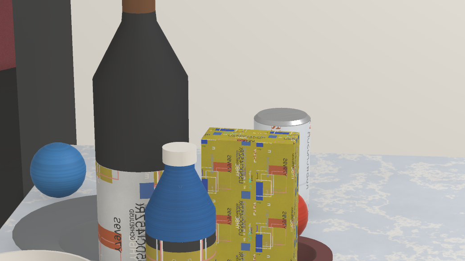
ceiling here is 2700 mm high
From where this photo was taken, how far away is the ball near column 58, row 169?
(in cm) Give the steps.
Real size ~ 6.6 cm
Opposite edges: (30, 170), (85, 170)
Size in the image = 85 - 30 = 55 px
Focal length ~ 1220 px
Depth = focal length * real size / size in the image = 1220 * 6.6 / 55 = 146.4 cm
